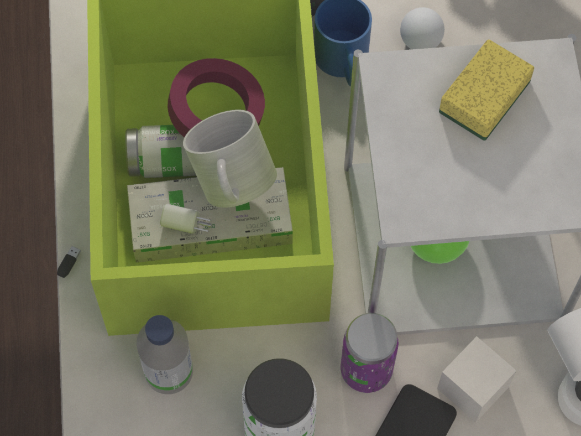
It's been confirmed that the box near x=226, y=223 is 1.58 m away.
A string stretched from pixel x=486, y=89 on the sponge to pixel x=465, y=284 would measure 0.29 m.
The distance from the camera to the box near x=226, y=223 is 1.58 m.
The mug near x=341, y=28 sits 1.72 m from the camera.
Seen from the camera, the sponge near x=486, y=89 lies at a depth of 1.37 m.
